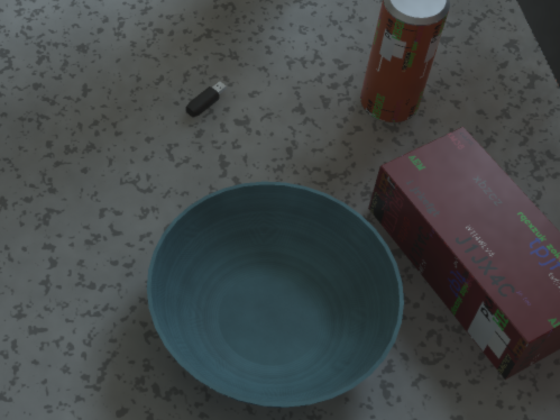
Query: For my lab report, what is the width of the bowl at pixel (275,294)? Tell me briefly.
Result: It's about 19 centimeters across.
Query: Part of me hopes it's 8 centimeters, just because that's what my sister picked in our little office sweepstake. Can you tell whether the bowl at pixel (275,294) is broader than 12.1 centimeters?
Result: Yes
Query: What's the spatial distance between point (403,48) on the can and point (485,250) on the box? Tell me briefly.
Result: Straight line: 18 centimeters.
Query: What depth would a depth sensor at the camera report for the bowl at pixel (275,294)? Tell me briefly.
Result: The camera is 81.8 centimeters from the bowl at pixel (275,294).
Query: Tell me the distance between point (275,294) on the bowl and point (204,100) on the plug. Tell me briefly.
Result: About 20.2 centimeters apart.
